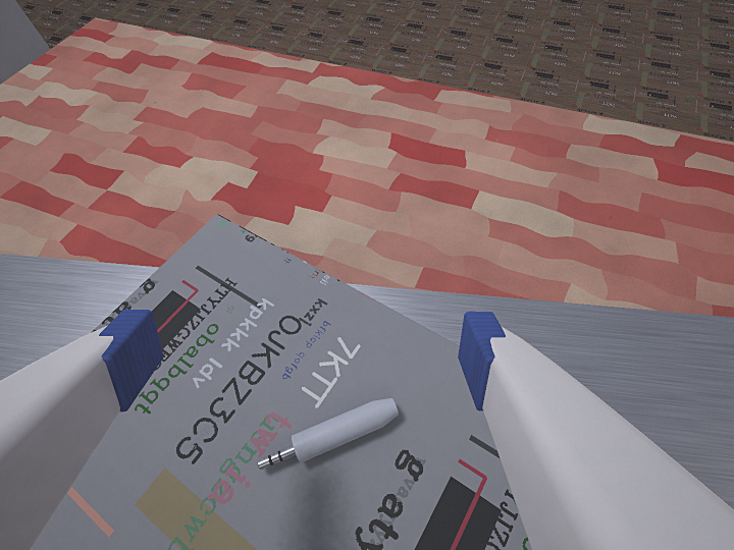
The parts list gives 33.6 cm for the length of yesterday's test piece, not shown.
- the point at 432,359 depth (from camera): 16.5 cm
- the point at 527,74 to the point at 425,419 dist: 171.5 cm
